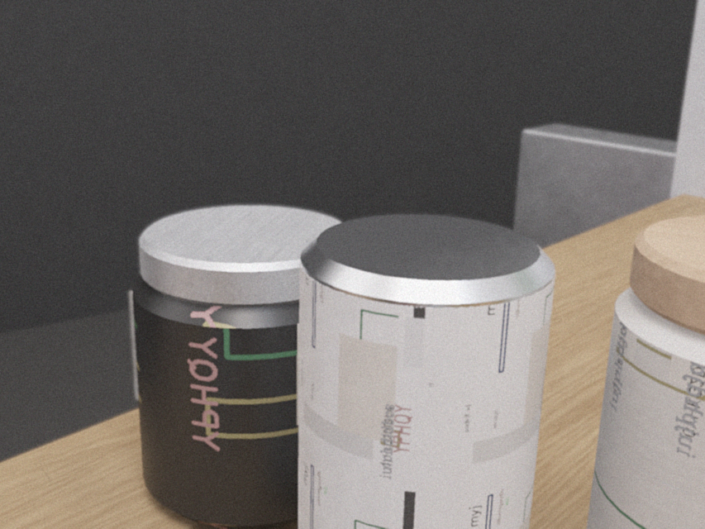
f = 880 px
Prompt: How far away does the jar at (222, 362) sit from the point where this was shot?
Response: 0.285 metres

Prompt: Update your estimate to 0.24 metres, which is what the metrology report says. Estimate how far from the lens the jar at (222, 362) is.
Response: 0.24 metres

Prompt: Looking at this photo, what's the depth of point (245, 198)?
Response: 2.244 metres

